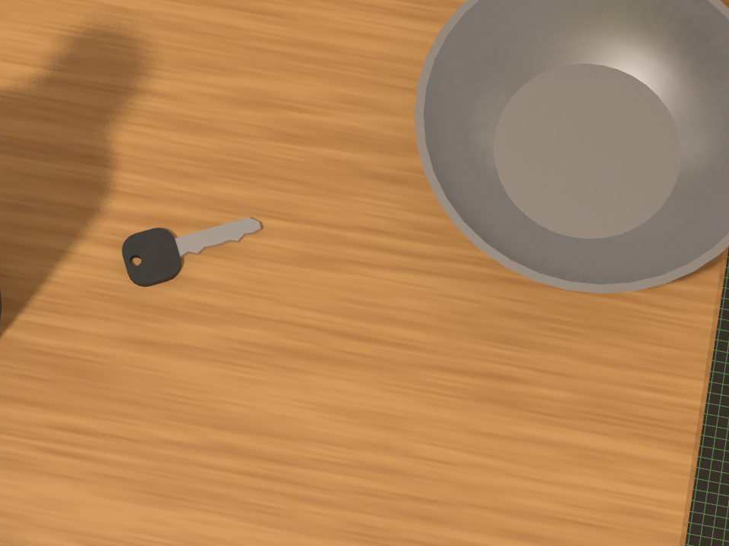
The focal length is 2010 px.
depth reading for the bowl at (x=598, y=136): 0.69 m
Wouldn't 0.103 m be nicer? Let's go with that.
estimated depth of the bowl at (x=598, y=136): 0.69 m
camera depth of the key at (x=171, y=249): 0.677 m
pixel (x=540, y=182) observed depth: 0.684 m
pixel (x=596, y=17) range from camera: 0.691 m
